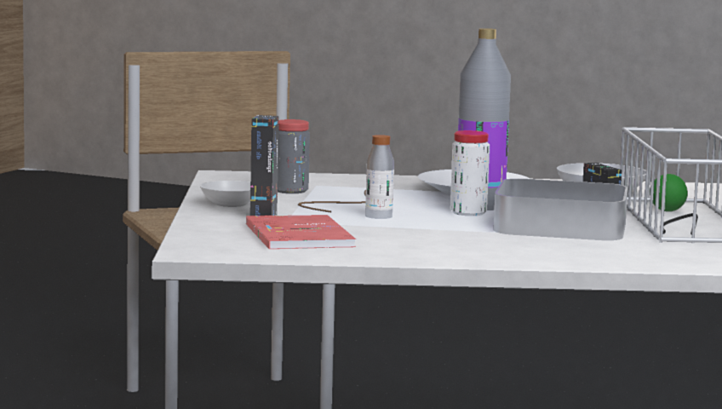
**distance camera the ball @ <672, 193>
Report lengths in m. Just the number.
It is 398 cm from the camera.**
3.98

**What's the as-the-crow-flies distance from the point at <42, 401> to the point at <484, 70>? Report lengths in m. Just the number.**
2.34

